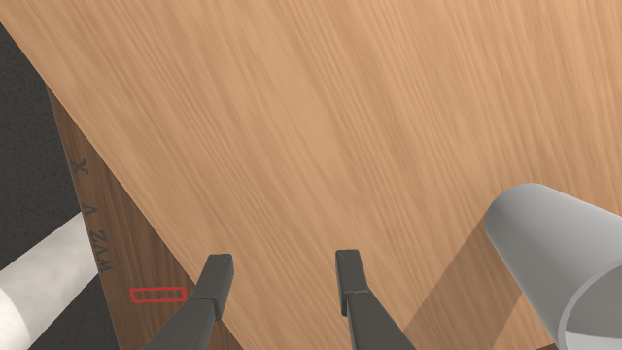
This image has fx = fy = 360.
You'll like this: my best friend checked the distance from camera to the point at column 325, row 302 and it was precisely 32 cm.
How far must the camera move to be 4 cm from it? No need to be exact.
28 cm
